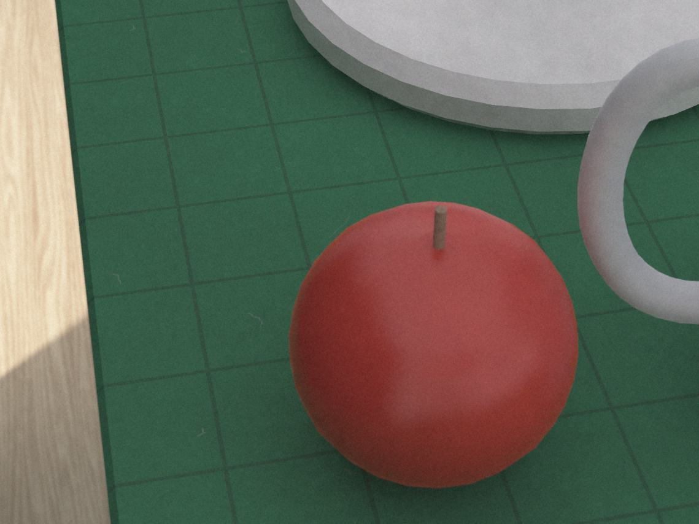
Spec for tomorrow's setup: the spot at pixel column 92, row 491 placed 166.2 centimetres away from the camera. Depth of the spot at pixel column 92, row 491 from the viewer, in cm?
149.3
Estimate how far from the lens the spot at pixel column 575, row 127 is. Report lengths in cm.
42.5
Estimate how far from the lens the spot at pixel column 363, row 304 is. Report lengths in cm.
30.6
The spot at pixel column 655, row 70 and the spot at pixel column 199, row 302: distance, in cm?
13.8
